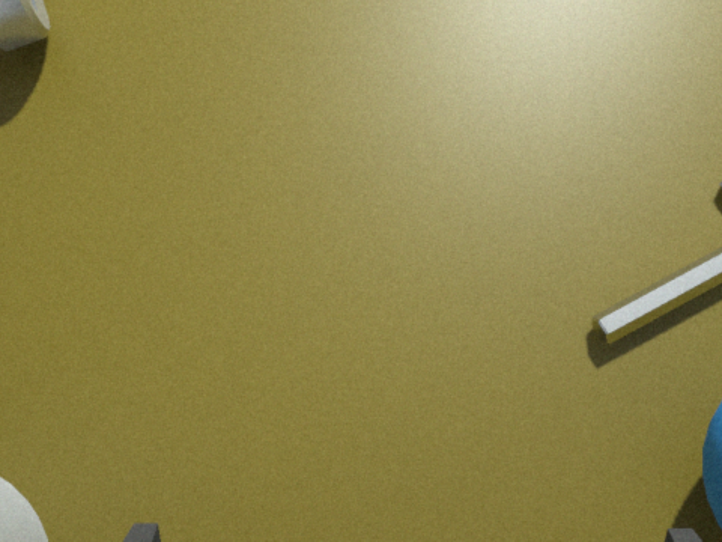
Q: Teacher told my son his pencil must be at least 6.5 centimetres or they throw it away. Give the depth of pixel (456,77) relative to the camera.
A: 21.7 centimetres.
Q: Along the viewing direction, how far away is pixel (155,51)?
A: 22.3 centimetres.
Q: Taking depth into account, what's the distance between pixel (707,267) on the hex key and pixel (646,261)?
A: 1.4 centimetres.
